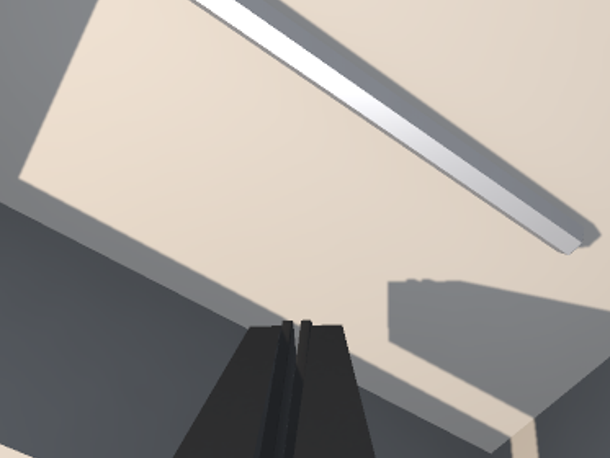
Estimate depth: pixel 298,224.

10 centimetres

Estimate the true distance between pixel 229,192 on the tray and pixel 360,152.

2.2 centimetres

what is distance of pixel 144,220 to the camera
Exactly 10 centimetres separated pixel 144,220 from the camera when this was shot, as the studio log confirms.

10 centimetres

